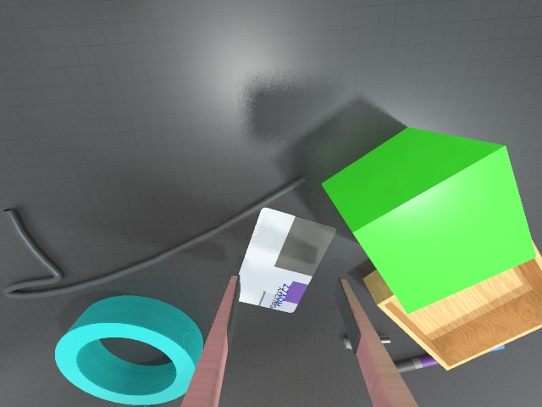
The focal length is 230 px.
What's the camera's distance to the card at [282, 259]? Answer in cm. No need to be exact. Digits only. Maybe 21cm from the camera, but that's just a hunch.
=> 16
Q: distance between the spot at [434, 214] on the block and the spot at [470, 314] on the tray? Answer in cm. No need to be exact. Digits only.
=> 17
